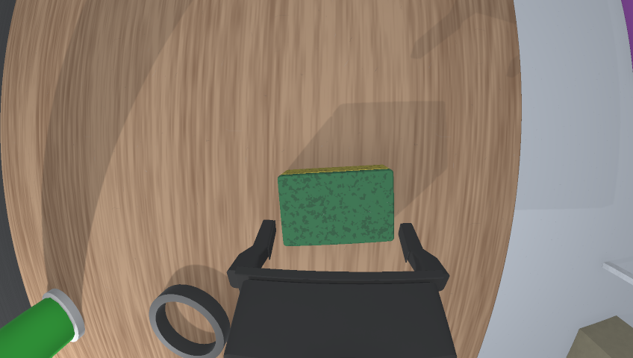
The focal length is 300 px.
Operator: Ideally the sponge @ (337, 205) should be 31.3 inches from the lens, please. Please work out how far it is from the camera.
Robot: The camera depth at the sponge @ (337, 205) is 9.1 inches.
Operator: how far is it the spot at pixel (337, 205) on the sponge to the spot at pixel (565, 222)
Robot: Straight-line distance, the spot at pixel (337, 205) on the sponge to the spot at pixel (565, 222): 63.5 inches.
